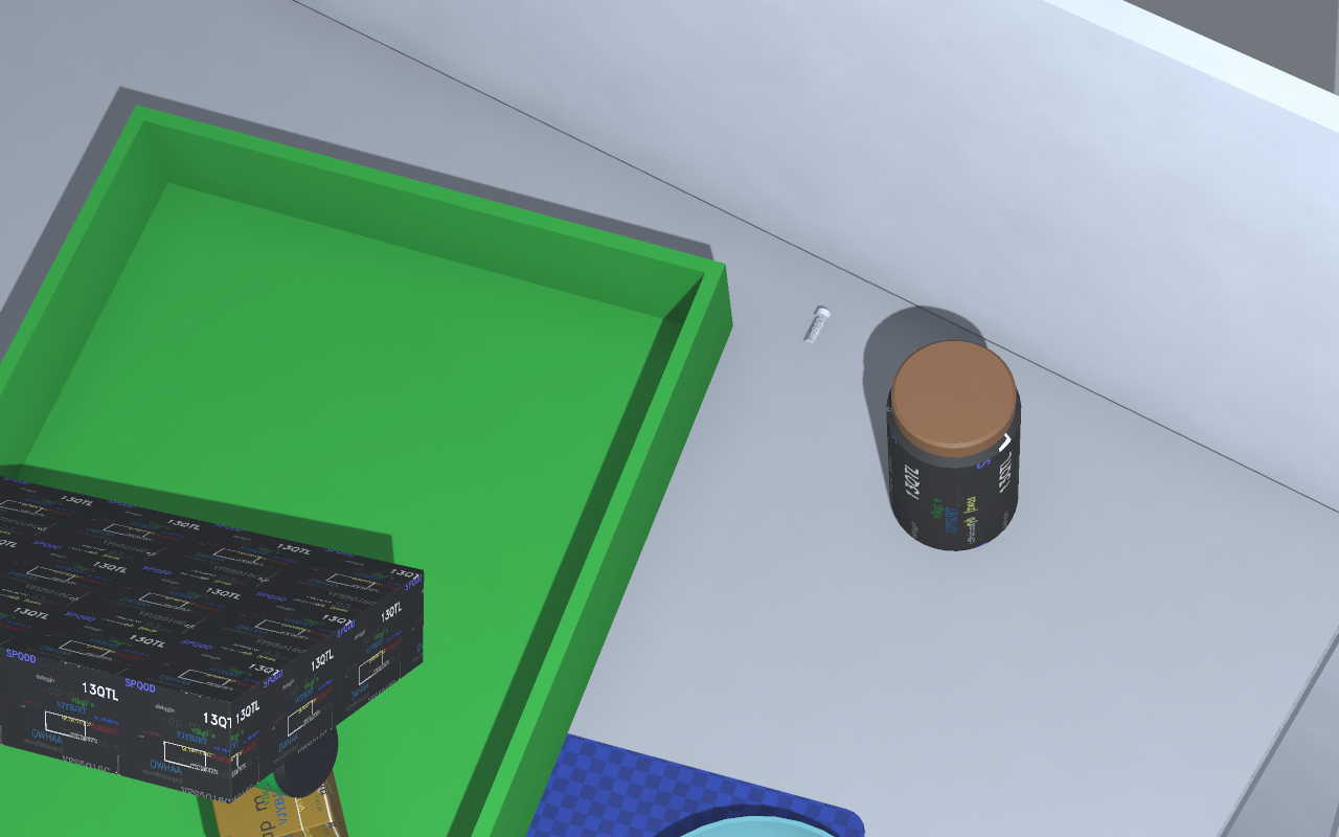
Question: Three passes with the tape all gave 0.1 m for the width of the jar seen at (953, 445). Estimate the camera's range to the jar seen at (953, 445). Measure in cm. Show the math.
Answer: True span ≈ 10.0 cm (as stated)
Edge pixels: (888, 445), (1019, 445)
Span in the image = 1019 - 888 = 131 px
Focal length ≈ 3190 px
Depth = focal length * true span / span in the image = 3190 * 10.0 / 131 = 243.5 cm
